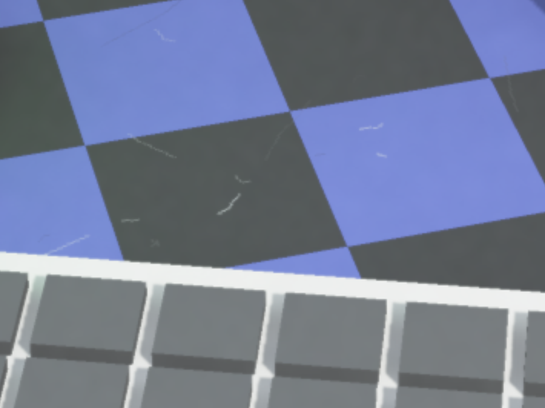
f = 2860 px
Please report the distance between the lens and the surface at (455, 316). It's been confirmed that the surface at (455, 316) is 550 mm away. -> 550 mm.
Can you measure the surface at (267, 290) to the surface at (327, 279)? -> Around 12 mm.
